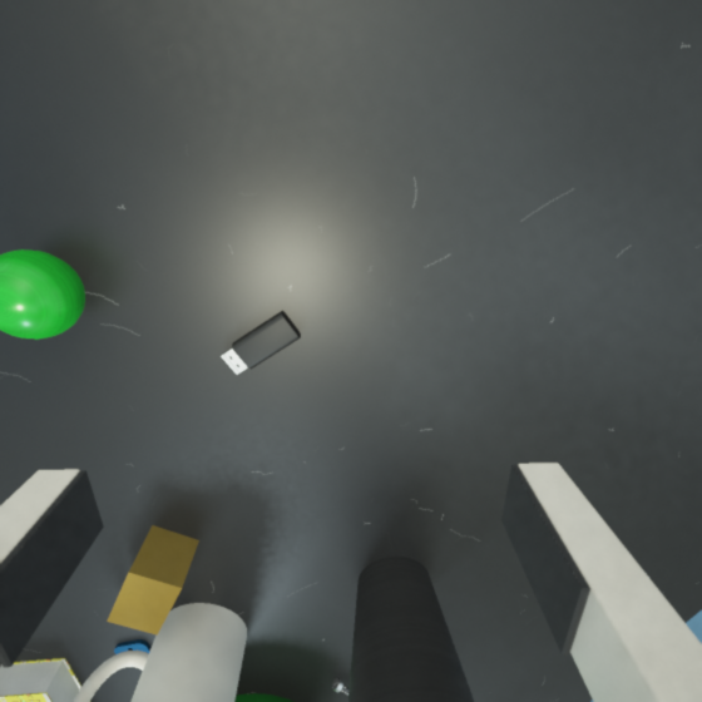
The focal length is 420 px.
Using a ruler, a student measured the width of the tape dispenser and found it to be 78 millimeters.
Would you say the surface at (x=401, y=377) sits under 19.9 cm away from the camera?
no
